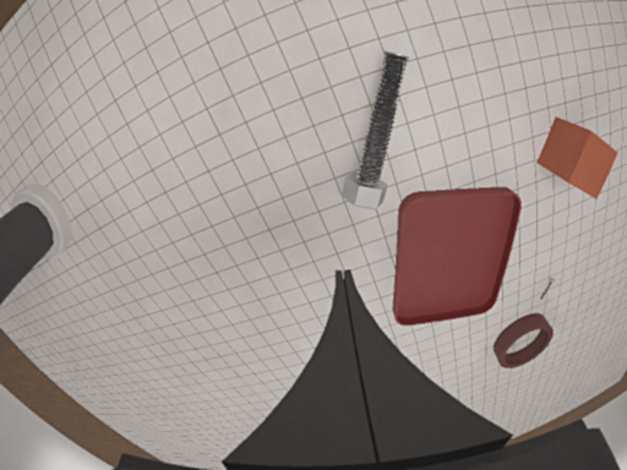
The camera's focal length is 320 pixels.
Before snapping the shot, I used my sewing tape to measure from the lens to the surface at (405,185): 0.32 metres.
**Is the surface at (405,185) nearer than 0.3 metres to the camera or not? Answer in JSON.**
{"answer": false}

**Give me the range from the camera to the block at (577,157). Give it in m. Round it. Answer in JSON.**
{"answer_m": 0.24}

